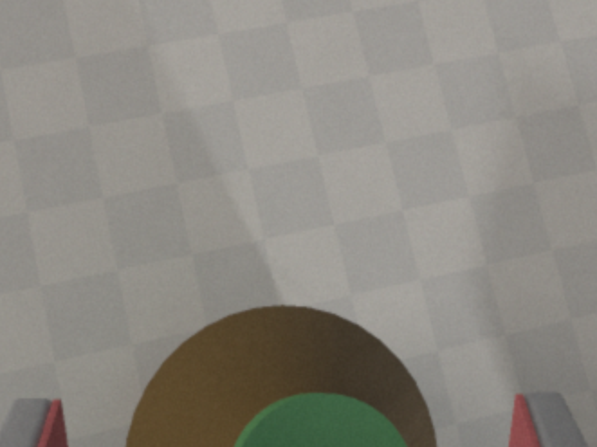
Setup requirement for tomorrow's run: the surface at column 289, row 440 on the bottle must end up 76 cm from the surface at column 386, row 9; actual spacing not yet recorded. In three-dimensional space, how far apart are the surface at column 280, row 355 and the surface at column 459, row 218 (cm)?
~17.2 cm

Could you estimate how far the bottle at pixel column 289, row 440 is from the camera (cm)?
~15.5 cm

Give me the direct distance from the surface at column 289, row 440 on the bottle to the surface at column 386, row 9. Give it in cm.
~23.7 cm

